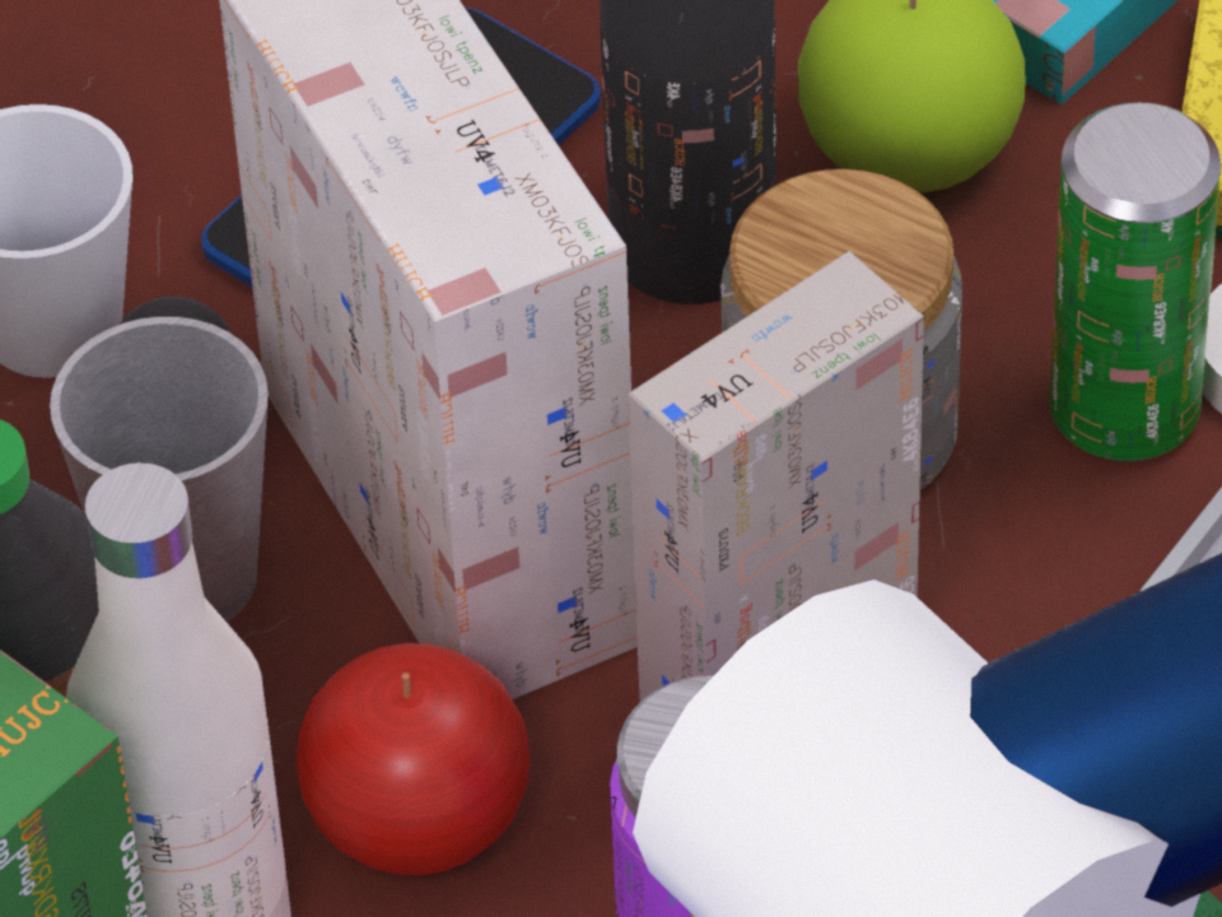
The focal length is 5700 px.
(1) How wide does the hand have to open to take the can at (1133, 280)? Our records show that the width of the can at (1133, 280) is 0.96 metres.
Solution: Roughly 0.05 metres. The 0.96 metres figure must have the wrong number or unit.
